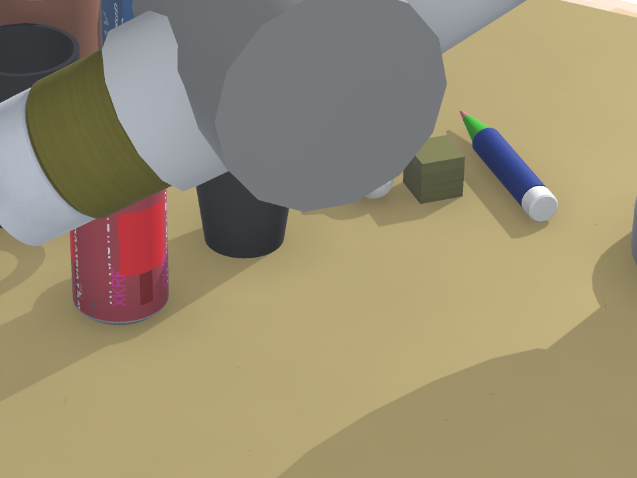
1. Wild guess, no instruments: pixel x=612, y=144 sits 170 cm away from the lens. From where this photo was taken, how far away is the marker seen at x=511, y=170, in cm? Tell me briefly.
Roughly 135.4 cm from the viewpoint.
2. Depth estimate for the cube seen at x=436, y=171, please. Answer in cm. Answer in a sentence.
I'd say 134.3 cm.
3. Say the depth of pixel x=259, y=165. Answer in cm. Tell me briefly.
95.7 cm or so.
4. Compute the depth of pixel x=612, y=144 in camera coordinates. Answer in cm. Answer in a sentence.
It's about 141.7 cm away.
